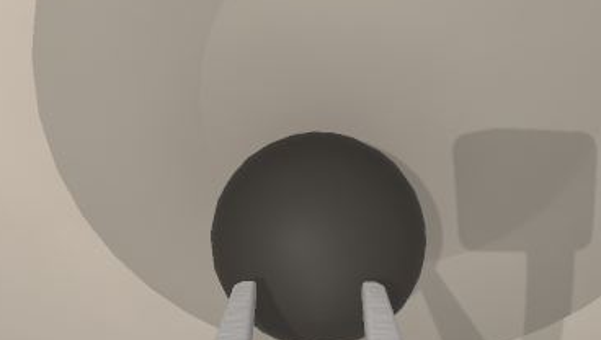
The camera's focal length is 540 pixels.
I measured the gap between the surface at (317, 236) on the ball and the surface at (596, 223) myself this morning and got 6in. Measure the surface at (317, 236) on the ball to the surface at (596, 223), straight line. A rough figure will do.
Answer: 6in
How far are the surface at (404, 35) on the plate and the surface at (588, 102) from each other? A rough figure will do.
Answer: 3in
